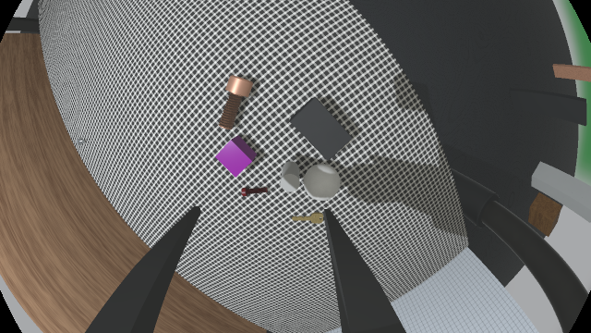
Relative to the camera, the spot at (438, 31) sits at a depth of 0.7 m.
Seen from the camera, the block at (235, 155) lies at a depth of 0.235 m.
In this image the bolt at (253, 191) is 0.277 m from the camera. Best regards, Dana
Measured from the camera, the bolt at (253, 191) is 0.277 m away.
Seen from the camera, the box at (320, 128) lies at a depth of 0.208 m.
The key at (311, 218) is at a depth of 0.299 m.
